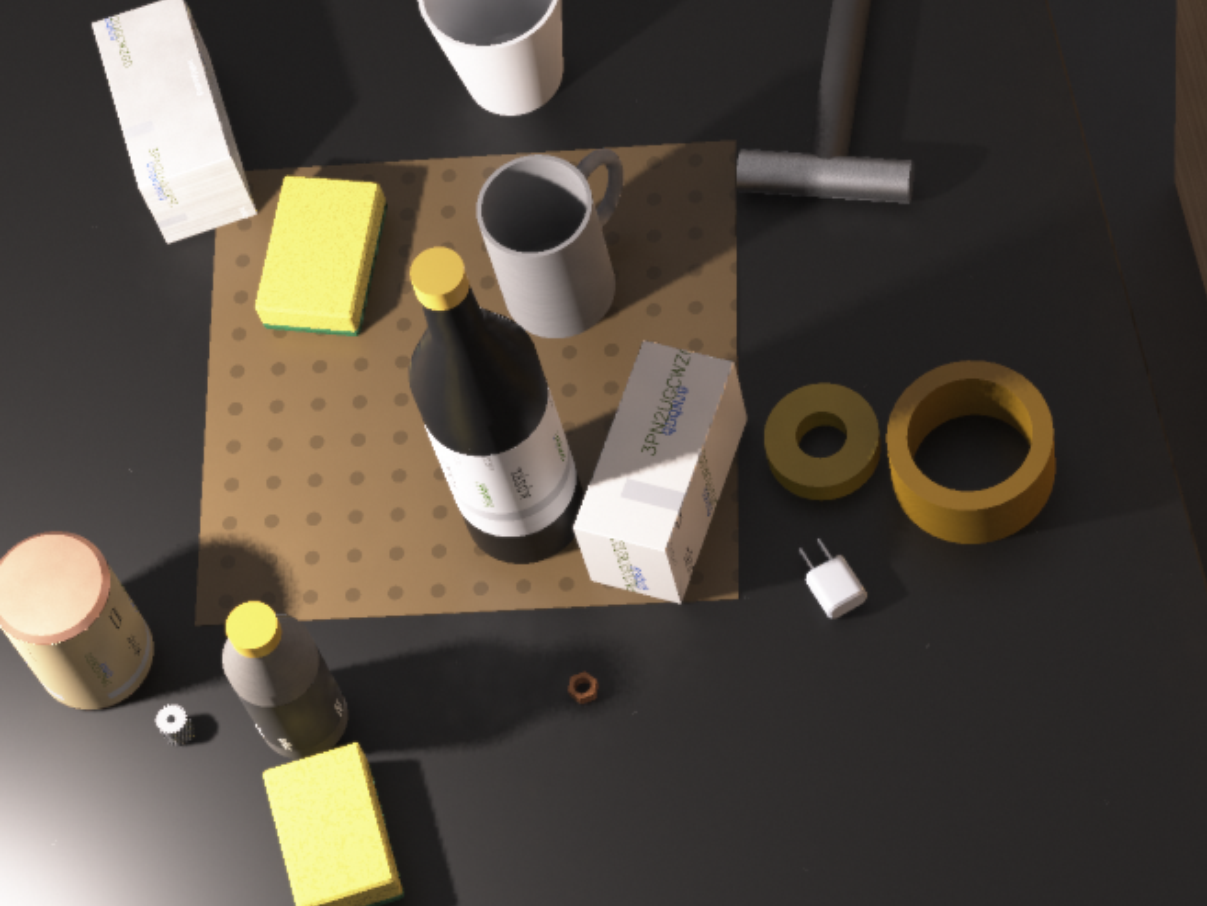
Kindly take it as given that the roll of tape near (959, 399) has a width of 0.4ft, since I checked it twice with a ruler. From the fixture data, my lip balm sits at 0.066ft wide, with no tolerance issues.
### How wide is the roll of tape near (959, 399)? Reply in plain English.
You said it's 0.4ft.

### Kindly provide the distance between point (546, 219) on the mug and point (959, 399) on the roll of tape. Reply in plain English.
I get 1.2ft.

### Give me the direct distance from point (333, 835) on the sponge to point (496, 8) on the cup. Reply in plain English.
2.3ft

